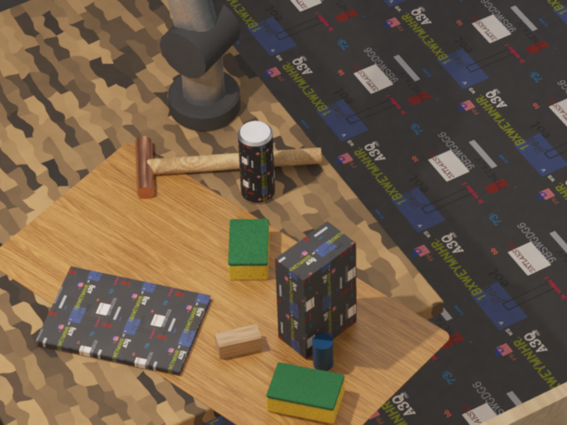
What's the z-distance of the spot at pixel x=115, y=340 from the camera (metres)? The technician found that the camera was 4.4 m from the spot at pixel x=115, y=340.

4.4 m

